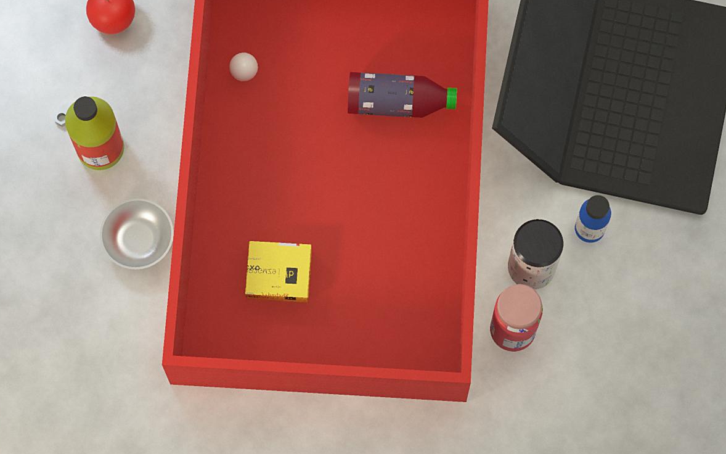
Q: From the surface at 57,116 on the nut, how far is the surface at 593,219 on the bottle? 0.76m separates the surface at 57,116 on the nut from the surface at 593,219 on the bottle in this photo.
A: 0.76m.
